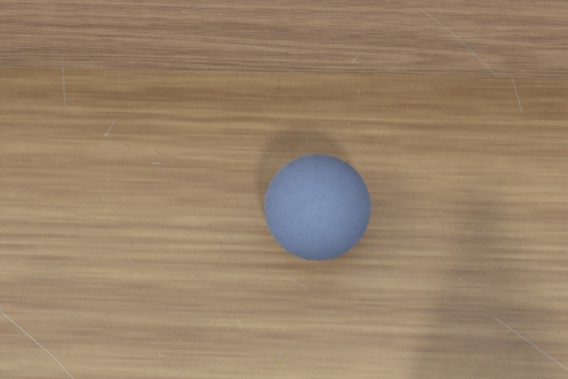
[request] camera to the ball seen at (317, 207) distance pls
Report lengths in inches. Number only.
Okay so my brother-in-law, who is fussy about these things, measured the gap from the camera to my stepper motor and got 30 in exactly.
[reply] 23.4
